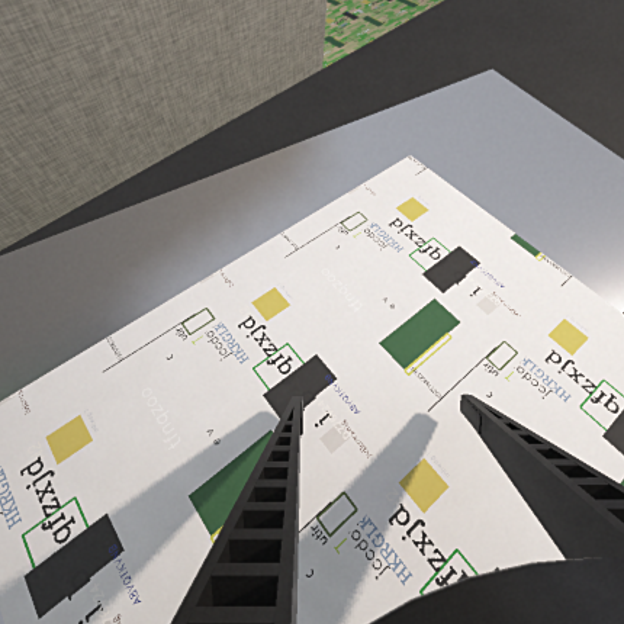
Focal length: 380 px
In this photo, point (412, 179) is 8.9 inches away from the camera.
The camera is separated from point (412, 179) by 8.9 inches.
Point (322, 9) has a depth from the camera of 23.1 inches.
